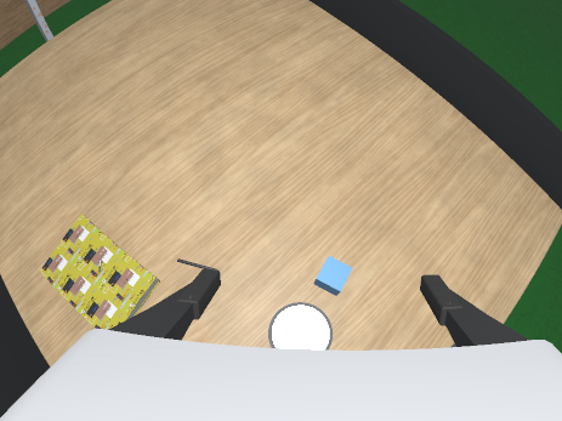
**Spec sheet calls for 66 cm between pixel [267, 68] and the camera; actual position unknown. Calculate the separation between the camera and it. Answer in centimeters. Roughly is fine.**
69 cm

